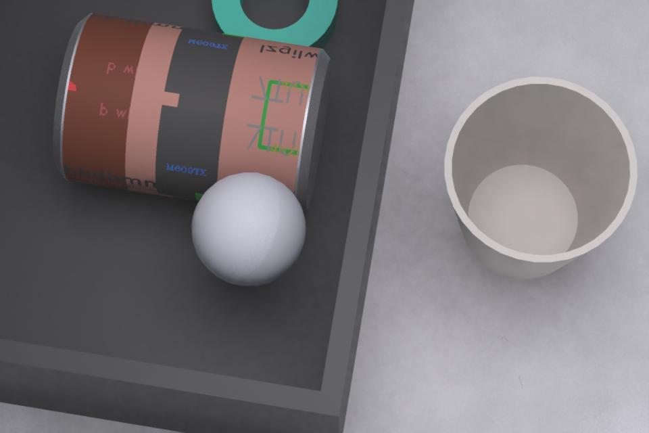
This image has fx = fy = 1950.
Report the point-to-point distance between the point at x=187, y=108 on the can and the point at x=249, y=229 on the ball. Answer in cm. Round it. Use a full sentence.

Measured in 3D, the distance from the point at x=187, y=108 on the can to the point at x=249, y=229 on the ball is 6 cm.

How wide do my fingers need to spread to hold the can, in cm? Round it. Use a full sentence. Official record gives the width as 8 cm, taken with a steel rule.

Edge to edge, the can spans 8 cm.

